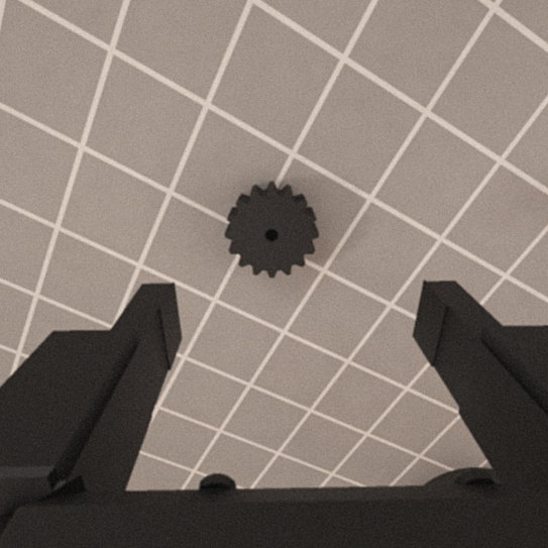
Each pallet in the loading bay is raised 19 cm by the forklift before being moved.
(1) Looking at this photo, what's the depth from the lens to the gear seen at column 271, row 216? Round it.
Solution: 18 cm, roughly.
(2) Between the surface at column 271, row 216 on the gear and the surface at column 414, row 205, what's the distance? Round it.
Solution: That's roughly 8 cm.
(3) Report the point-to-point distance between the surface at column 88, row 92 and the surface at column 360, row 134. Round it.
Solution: About 14 cm, straight-line.
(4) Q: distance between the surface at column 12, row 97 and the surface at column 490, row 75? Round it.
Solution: Somewhere around 24 cm.
